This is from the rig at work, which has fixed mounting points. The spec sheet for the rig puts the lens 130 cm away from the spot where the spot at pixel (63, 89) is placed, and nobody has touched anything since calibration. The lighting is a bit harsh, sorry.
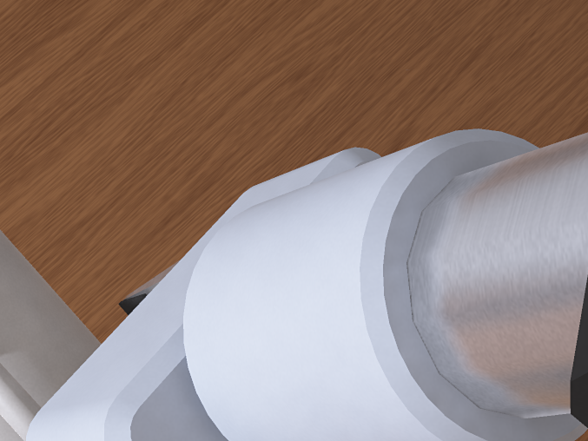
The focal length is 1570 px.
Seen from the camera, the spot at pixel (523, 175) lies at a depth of 22.4 cm.
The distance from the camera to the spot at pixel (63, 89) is 130 cm.
